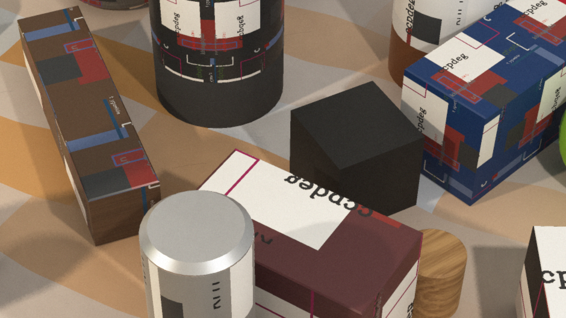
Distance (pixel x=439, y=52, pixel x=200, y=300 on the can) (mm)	265
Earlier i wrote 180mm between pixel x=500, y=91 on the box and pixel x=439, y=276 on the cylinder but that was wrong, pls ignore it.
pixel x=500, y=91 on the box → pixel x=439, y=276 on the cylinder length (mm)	127
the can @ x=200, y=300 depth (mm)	525
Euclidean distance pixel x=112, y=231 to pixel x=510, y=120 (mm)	247
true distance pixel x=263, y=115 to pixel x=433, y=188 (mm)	127
